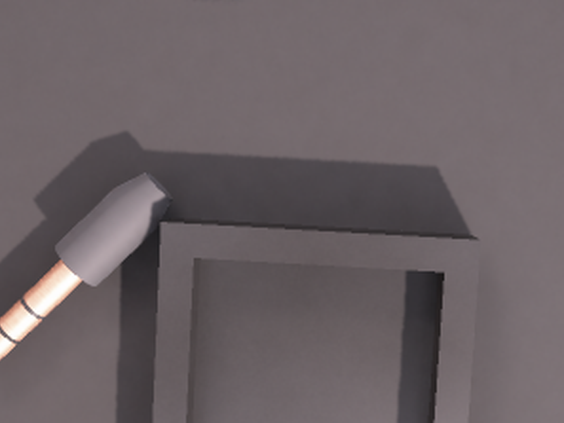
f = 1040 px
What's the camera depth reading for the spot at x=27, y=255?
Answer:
Depth: 9 inches.
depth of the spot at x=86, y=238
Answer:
Its depth is about 8.5 inches.
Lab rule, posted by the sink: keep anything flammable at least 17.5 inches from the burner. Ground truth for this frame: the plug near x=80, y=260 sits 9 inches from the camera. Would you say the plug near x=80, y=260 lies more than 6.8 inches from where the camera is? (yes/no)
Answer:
Yes.
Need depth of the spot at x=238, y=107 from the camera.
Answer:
It's 9.4 inches away.
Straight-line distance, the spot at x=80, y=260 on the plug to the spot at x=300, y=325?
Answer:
I get 2 inches.
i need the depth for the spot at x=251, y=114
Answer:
That's 9.4 inches.
